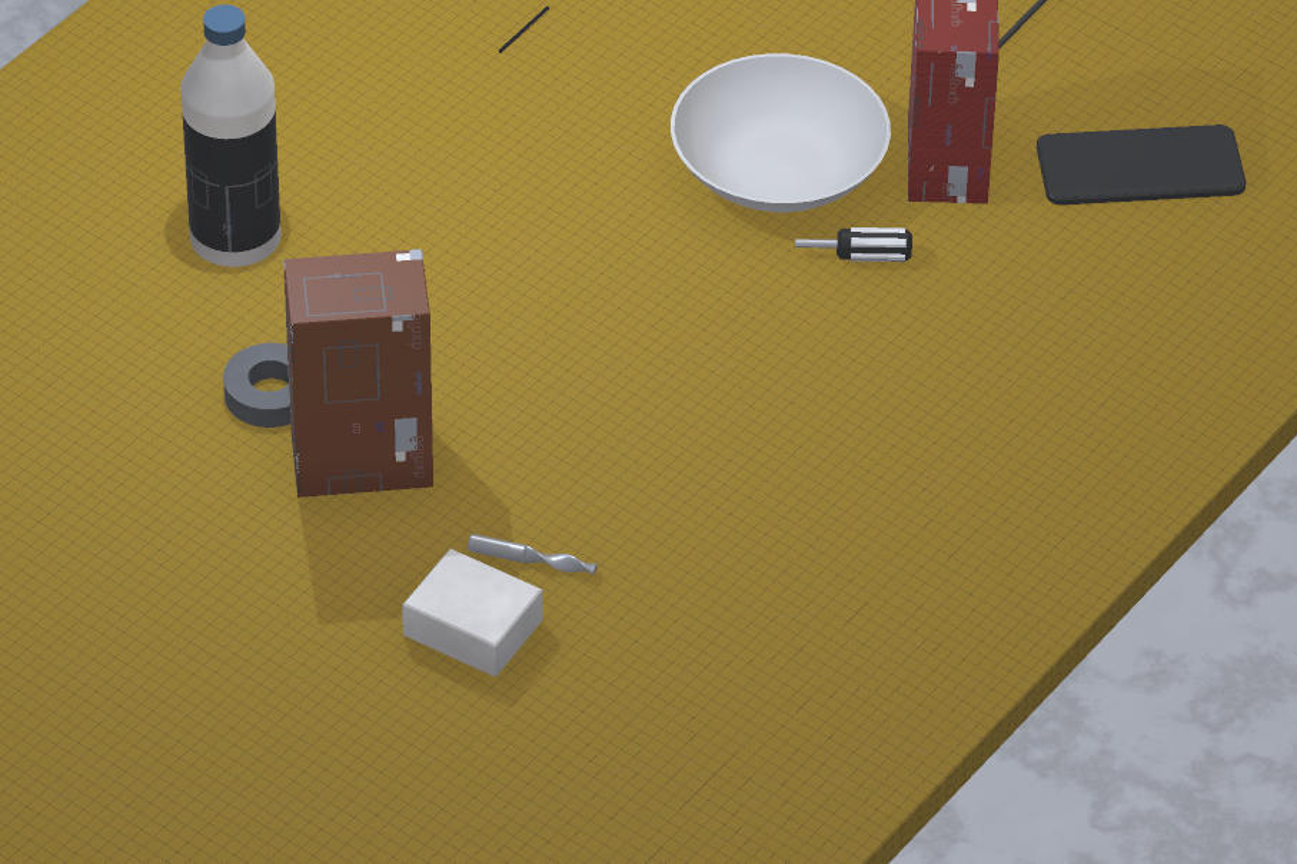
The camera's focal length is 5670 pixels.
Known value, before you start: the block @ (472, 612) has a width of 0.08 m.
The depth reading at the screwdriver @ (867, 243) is 4.05 m.
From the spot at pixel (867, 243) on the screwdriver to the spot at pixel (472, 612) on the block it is 0.46 m.
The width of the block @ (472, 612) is 0.08 m.
